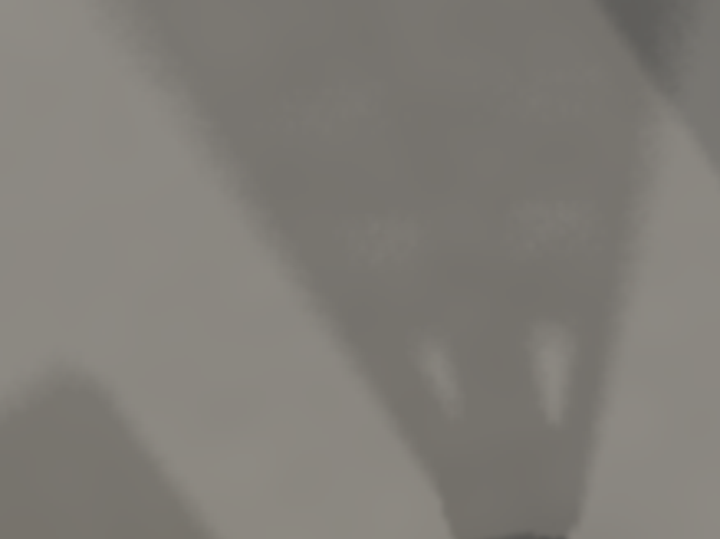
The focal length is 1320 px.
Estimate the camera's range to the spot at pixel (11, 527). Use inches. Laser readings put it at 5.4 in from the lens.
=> 5.4 in
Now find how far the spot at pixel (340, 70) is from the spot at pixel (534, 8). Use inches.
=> 0.7 in
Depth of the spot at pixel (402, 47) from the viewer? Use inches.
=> 4.8 in
